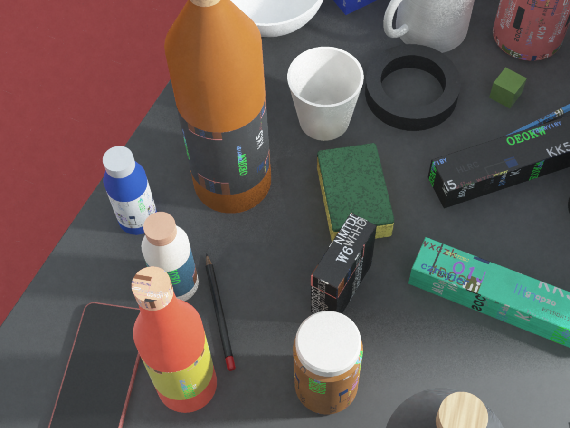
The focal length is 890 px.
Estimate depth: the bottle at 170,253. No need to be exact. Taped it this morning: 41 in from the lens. 41 in
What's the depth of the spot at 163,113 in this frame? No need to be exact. 51 in
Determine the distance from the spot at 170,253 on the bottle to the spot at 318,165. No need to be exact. 11 in
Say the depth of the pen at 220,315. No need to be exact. 44 in
